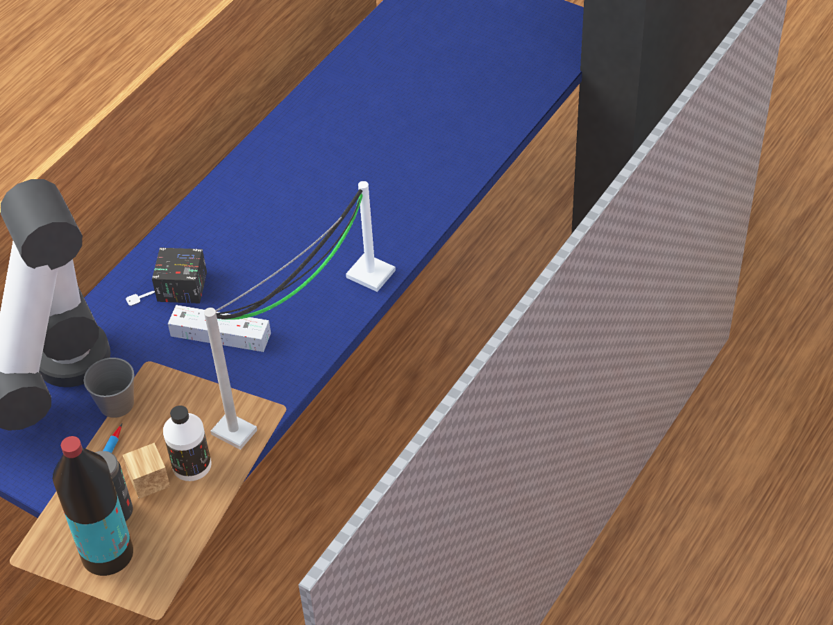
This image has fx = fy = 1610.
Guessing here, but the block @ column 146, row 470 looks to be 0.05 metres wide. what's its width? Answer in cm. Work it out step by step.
Distance ≈ 274.2 cm
Edges: (130, 477), (163, 464)
Size in pixels = sqrt((163 - 130)^2 + (477 - 464)^2) = 35 px
Actual size = distance * size in pixels / focal length = 274.2 * 35 / 1610 = 6.0 cm
